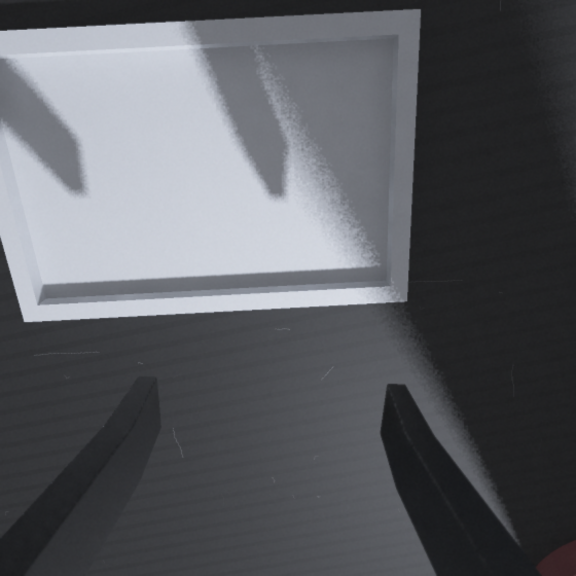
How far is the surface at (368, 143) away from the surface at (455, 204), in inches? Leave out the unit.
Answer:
1.9
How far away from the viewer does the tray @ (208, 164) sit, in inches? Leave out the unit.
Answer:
7.5
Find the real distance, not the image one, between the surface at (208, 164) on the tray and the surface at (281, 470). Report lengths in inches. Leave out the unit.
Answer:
6.7
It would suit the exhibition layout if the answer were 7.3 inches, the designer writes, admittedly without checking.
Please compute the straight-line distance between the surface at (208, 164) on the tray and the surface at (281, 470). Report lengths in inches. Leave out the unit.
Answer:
6.7
